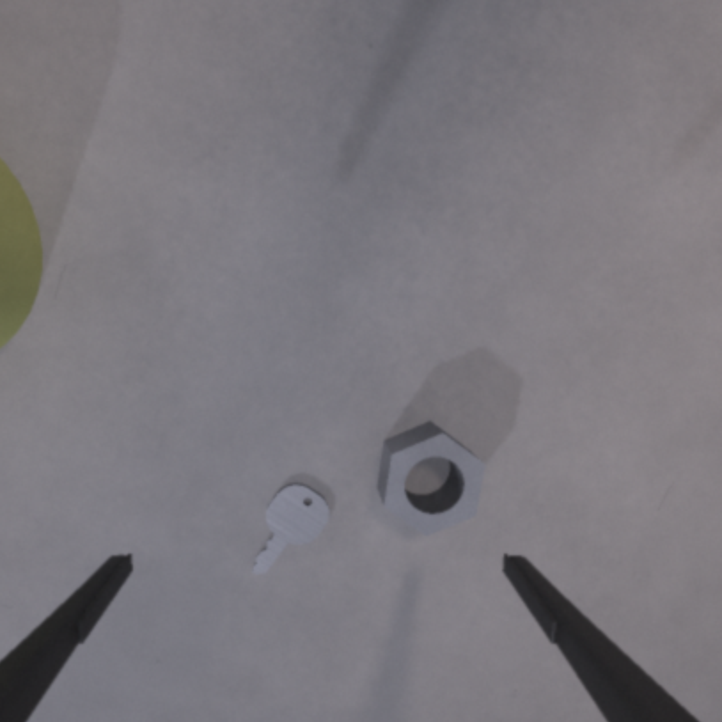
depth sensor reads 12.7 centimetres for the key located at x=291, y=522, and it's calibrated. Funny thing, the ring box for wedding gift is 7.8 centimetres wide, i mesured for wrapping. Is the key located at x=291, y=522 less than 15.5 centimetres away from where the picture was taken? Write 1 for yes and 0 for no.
1

